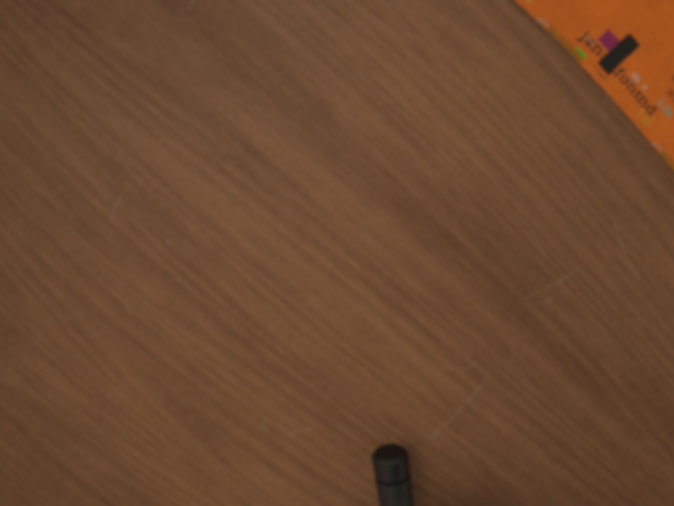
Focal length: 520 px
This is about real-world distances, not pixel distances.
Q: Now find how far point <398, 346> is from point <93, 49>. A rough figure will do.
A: 13 centimetres
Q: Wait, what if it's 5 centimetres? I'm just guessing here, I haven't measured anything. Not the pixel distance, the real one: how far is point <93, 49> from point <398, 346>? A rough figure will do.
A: 13 centimetres
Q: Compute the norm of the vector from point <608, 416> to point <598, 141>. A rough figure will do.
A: 9 centimetres
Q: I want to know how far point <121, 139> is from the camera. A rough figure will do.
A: 15 centimetres
